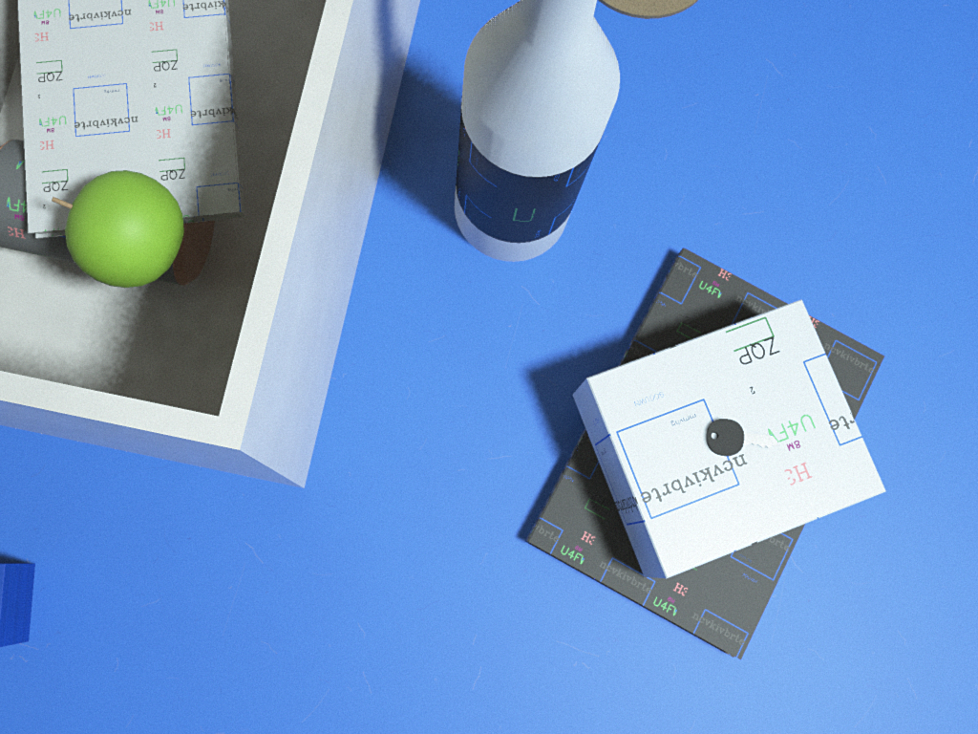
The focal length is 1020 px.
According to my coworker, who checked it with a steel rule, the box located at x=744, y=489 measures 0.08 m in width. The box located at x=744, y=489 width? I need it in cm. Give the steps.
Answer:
Physical size ≈ 8.0 cm, as given
There's nothing to calculate: the width is 8.0 cm.
